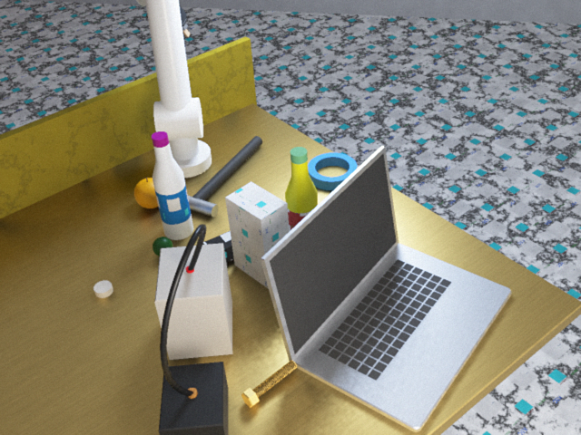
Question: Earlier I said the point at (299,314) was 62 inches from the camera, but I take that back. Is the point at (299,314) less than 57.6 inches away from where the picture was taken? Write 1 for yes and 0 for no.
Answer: 1

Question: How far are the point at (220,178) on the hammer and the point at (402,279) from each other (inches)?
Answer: 19

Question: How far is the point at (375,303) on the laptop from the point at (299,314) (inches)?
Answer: 6.7

